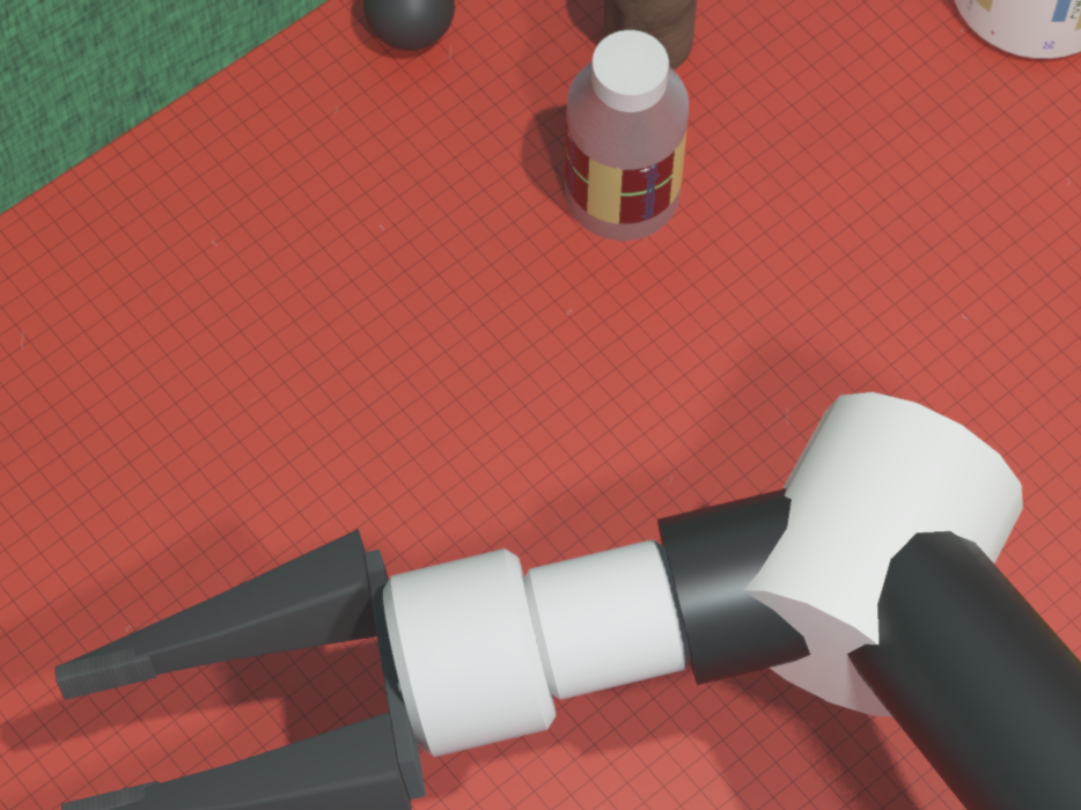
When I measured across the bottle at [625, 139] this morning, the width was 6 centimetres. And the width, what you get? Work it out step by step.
True size ≈ 6.0 cm (given)
Answer: 6.0 cm
